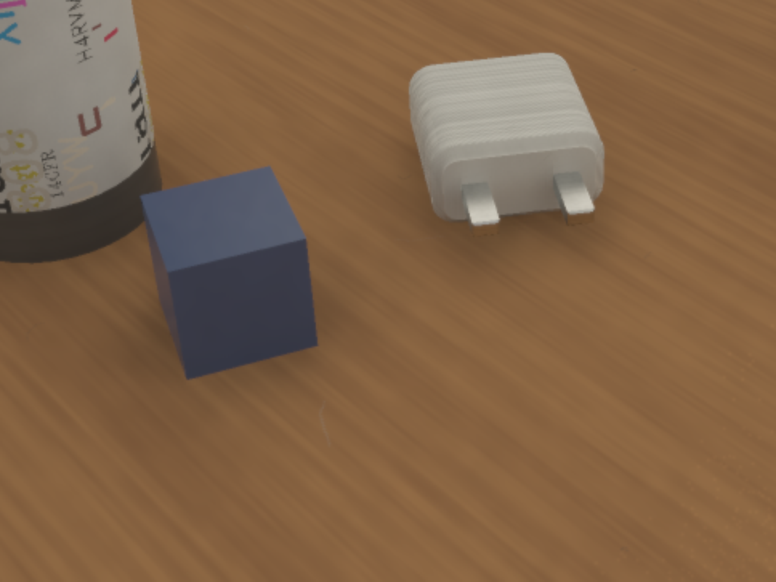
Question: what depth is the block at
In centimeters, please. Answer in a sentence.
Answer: The block sits about 31 centimeters away.

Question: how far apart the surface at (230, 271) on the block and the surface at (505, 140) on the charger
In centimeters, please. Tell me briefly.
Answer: Roughly 8 centimeters in a straight line.

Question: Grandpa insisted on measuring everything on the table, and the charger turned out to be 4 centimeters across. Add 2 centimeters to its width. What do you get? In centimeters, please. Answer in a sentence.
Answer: It works out to 6 centimeters.

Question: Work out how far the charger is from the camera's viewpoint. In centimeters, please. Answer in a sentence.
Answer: That's 33 centimeters.

